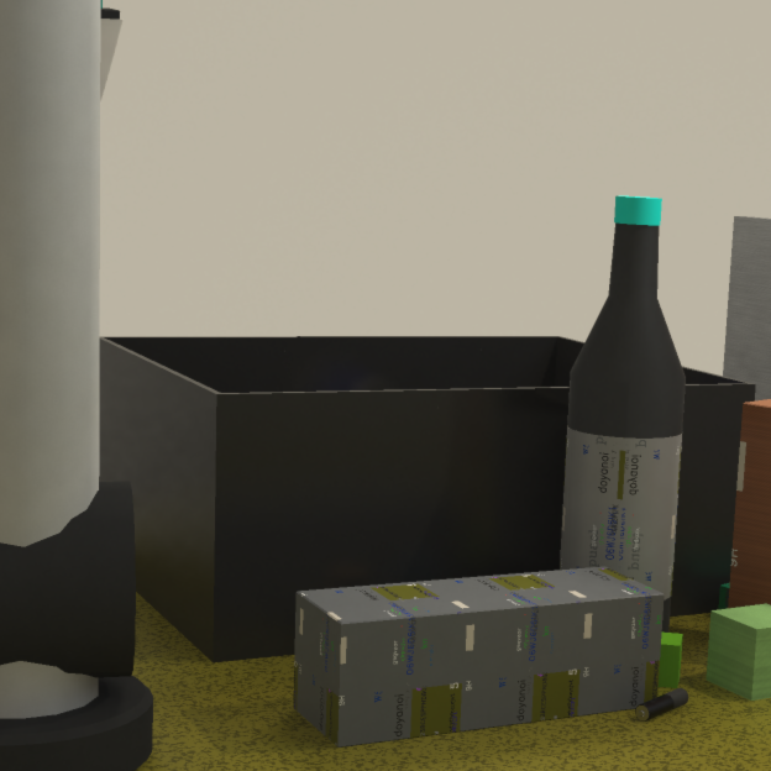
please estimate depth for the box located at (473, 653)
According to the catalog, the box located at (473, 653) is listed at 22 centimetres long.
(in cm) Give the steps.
Real span ≈ 22.0 cm (your figure)
Opposite edges: (294, 671), (660, 641)
Apparent span = sqrt((660 - 294)^2 + (671 - 641)^2) = 367 px
Focal length ≈ 1680 px
Depth = focal length * real span / apparent span = 1680 * 22.0 / 367 = 100.7 cm
